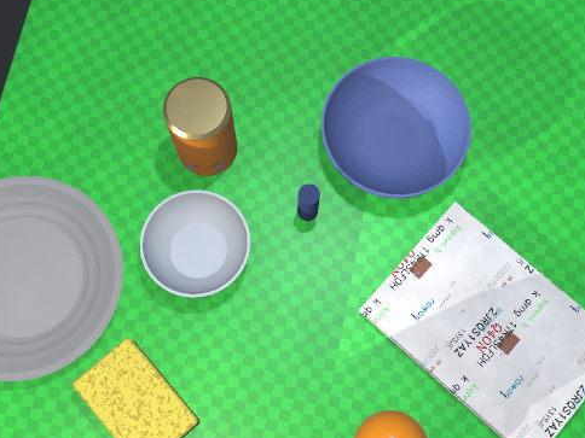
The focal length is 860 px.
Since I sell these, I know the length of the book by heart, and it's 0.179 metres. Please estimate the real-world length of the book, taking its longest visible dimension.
0.179 metres
